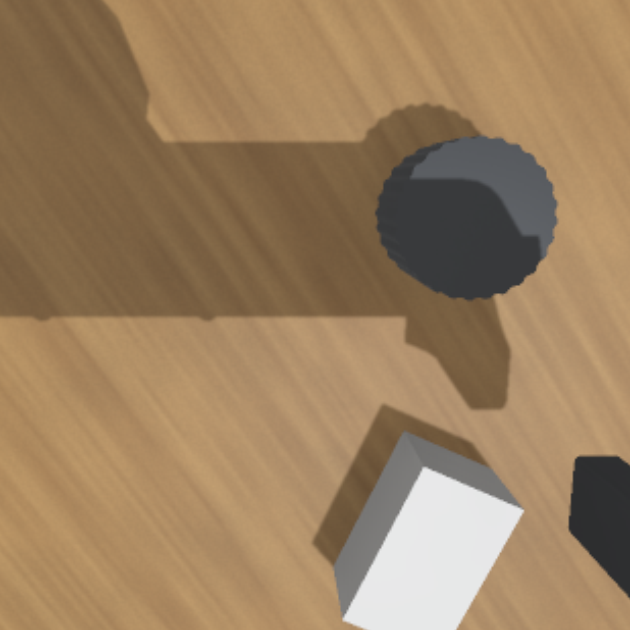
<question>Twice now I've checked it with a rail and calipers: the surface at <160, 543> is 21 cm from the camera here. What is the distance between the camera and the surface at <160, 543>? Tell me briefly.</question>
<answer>It's 21 cm, as stated.</answer>
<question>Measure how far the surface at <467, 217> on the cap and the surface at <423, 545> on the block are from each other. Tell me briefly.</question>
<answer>8.4 cm</answer>
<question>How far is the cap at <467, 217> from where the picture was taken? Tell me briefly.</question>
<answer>It's 16.9 cm away.</answer>
